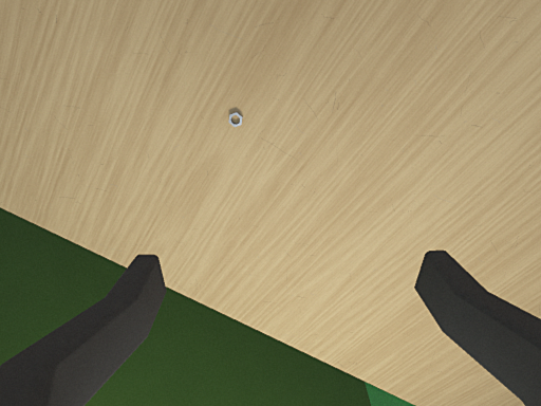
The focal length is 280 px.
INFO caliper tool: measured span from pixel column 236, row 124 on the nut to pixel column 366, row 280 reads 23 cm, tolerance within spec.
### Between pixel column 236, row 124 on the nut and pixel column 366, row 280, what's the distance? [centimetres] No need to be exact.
23 cm

